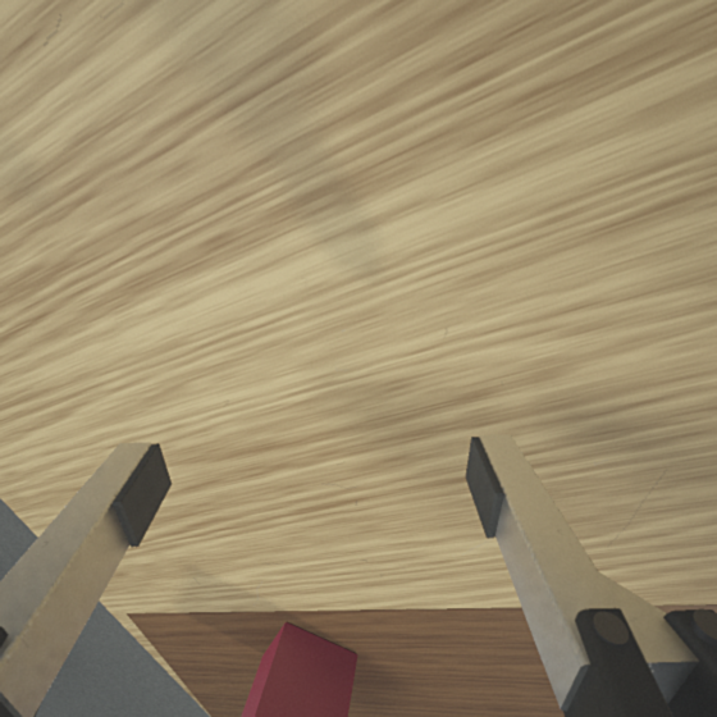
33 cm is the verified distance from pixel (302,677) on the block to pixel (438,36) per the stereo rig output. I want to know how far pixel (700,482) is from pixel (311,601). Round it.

around 22 cm

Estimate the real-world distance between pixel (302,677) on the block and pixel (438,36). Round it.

33 cm

